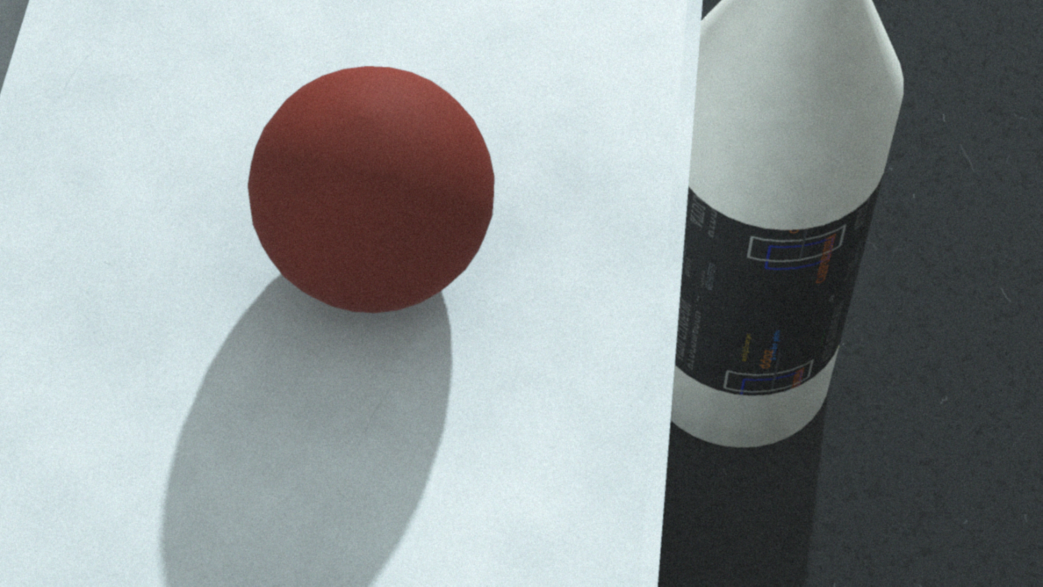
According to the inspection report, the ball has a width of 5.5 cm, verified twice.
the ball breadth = 5.5 cm
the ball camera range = 47.3 cm
